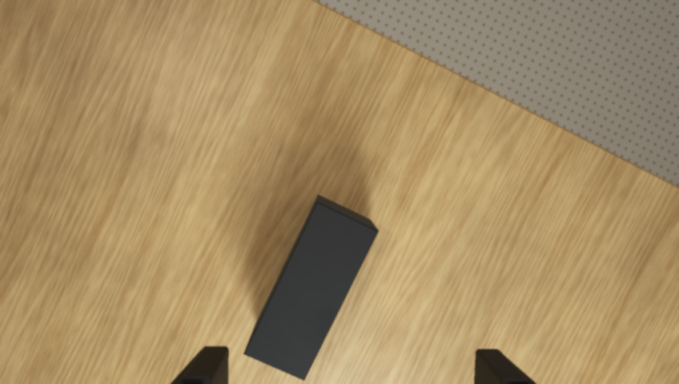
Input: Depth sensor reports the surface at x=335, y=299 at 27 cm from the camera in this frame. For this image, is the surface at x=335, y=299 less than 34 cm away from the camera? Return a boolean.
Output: true
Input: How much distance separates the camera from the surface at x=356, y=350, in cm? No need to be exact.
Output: 33 cm
